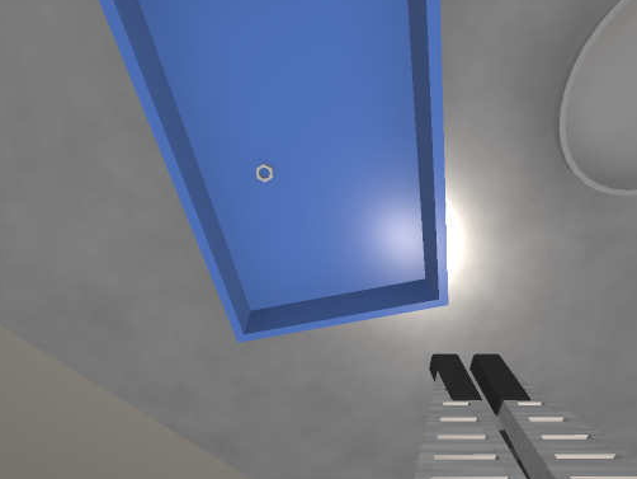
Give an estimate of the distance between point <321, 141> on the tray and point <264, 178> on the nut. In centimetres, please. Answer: 4 centimetres
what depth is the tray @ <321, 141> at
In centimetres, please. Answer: 18 centimetres
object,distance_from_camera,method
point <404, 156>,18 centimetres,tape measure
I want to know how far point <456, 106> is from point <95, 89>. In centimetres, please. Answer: 20 centimetres
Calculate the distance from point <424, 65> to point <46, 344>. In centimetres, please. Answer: 33 centimetres
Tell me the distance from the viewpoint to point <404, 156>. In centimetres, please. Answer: 18 centimetres
